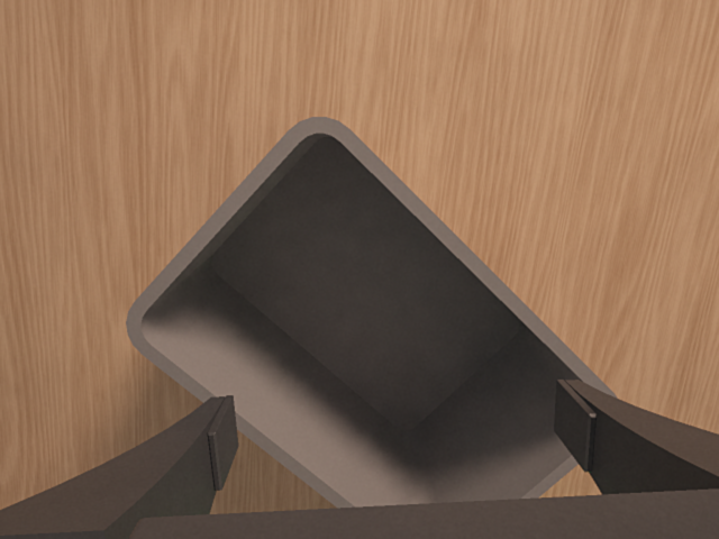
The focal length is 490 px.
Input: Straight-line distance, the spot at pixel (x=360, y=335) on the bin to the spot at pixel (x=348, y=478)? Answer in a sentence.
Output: The Euclidean distance from the spot at pixel (x=360, y=335) on the bin to the spot at pixel (x=348, y=478) measures 75 mm.
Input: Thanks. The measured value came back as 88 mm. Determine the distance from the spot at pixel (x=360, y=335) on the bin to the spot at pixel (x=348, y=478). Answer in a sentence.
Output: In the real scene, the spot at pixel (x=360, y=335) on the bin and the spot at pixel (x=348, y=478) are separated by 88 mm, point to point.
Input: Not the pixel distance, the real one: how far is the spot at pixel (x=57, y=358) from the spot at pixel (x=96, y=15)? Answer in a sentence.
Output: The Euclidean distance from the spot at pixel (x=57, y=358) to the spot at pixel (x=96, y=15) measures 182 mm.
